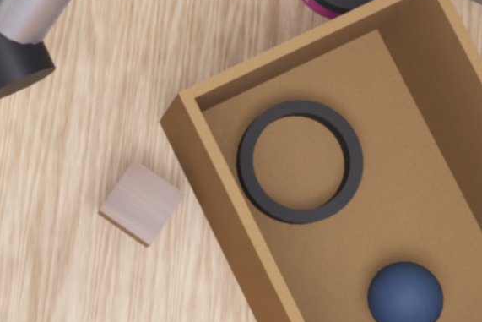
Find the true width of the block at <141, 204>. roughly 4.7 centimetres
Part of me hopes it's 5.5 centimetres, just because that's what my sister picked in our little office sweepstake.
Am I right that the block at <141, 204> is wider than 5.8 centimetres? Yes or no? no
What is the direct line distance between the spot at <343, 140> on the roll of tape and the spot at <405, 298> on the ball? They're about 13.2 centimetres apart.
